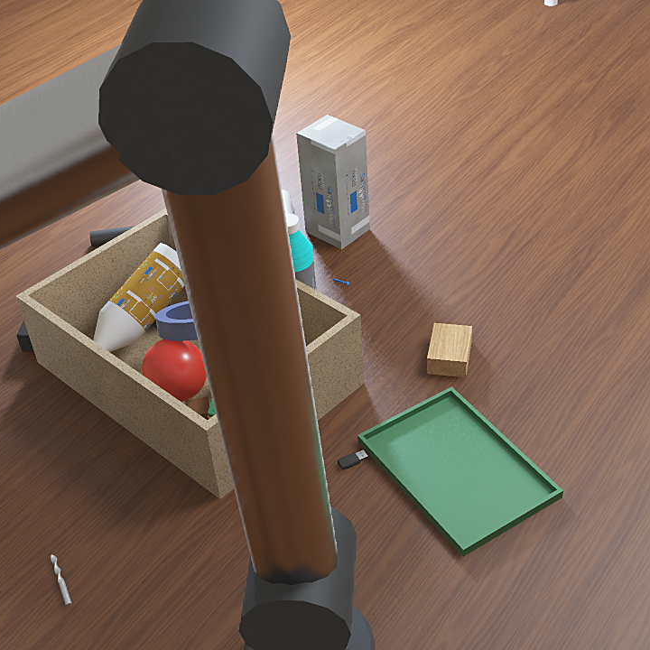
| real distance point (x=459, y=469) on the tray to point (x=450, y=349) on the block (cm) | 19 |
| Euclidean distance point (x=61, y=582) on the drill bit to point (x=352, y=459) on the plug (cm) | 37 |
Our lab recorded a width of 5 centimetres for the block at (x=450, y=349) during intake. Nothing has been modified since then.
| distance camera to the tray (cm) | 118 |
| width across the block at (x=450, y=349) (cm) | 5 |
